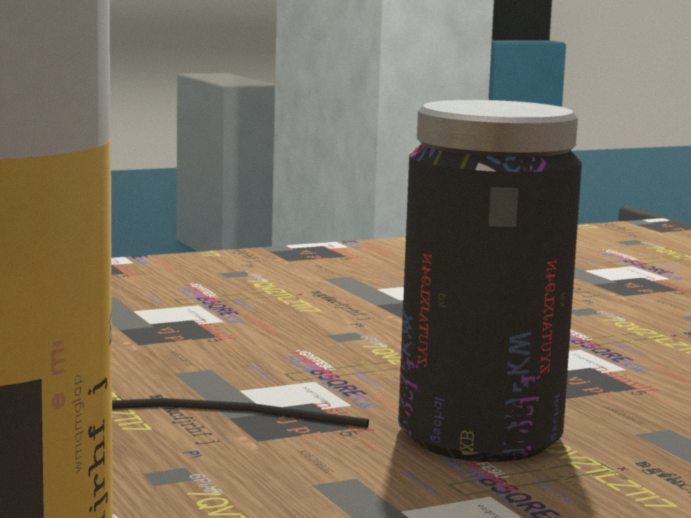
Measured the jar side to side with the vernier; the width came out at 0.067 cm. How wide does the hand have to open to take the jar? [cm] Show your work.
0.067 cm can't be right, so I'll go by the picture.
Depth: about 55.6 cm
Opposite edges: (404, 276), (572, 285)
Apparent size = sqrt((572 - 404)^2 + (285 - 276)^2) = 168 px
Focal length: about 1400 px
Real size = depth * apparent size / focal length = 55.6 * 168 / 1400 = 6.7 cm
